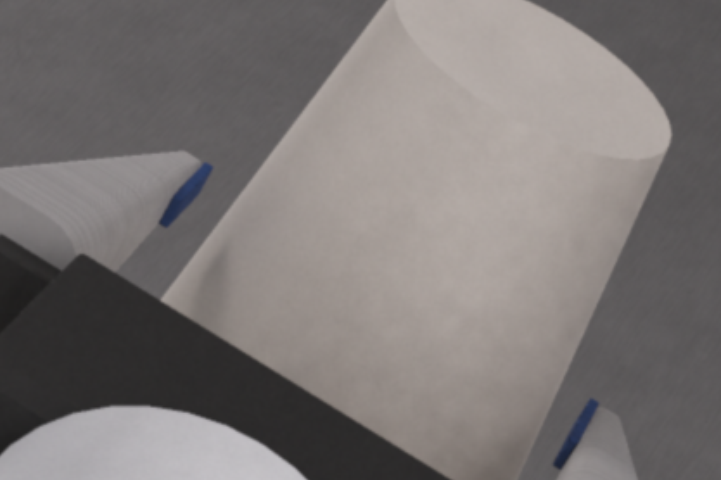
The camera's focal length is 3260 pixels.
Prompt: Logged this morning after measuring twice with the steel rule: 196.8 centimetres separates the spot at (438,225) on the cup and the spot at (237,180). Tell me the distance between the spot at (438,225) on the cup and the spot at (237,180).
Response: 196.8 centimetres

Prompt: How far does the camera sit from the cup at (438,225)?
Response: About 63.3 centimetres

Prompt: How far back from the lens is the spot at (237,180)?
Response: About 259.7 centimetres

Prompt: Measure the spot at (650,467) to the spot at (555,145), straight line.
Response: About 173.1 centimetres

